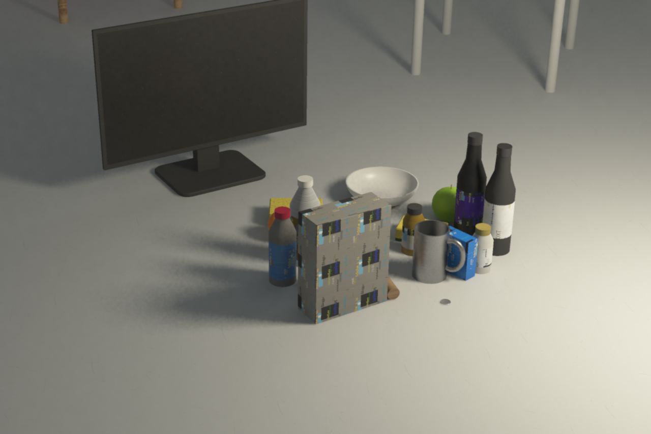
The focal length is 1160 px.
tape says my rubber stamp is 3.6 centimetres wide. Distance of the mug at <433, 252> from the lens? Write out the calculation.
Real span: about 9.9 cm
Edges: (413, 251), (464, 253)
Span in the image = sqrt((464 - 413)^2 + (253 - 251)^2) = 51 px
Distance from the camera = focal length * real span / span in the image = 1160 * 9.9 / 51 = 225.2 cm
